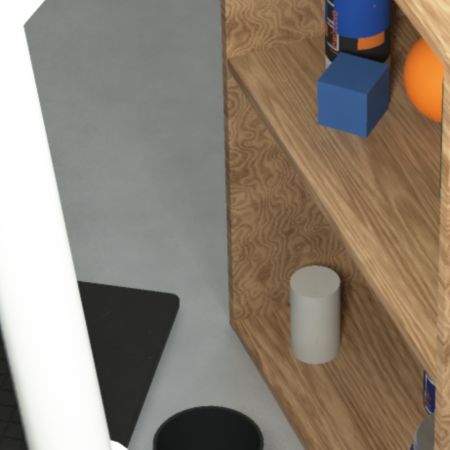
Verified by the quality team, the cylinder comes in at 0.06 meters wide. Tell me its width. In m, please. 0.06
